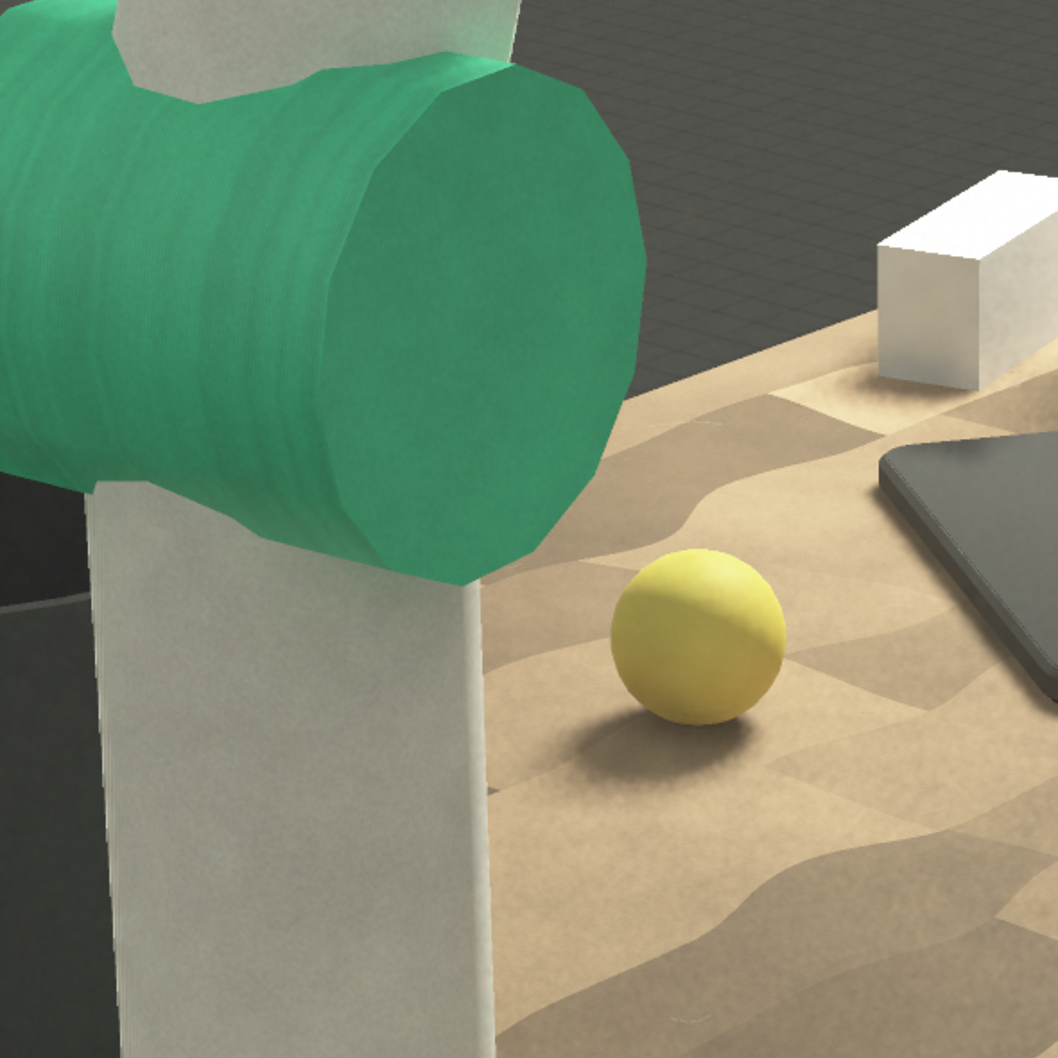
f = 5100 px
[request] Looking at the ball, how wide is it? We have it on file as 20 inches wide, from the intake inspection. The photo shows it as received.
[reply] That 20 inches doesn't fit this picture. I'd estimate 1.4 inches.
